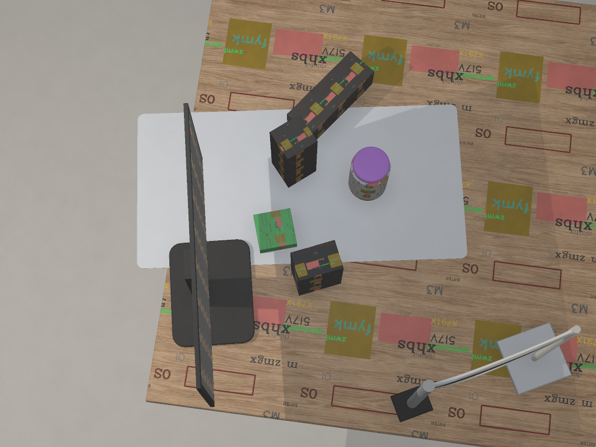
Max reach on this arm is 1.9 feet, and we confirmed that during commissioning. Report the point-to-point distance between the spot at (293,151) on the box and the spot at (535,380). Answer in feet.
2.2 feet
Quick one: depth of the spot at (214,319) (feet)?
Its depth is about 7.6 feet.
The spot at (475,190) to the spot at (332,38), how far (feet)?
1.5 feet
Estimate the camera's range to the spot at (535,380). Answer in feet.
Somewhere near 7.5 feet.
